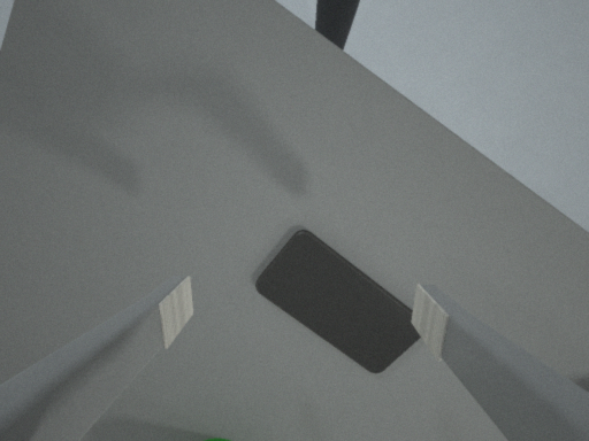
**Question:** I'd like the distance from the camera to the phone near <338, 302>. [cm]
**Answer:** 20.5

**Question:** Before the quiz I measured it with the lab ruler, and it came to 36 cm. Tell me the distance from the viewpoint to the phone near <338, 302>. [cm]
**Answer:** 36

